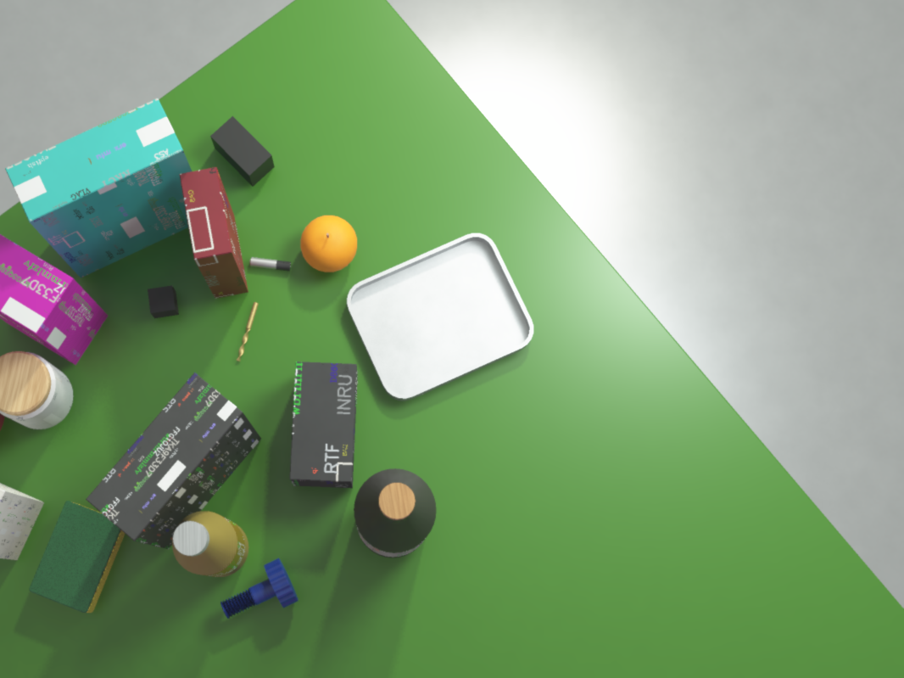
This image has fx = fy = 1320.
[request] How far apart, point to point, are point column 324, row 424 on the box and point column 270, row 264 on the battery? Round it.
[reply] 21 centimetres.
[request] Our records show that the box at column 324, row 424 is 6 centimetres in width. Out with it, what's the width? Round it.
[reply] 6 centimetres.
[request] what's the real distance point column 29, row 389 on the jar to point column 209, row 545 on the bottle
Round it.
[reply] 26 centimetres.
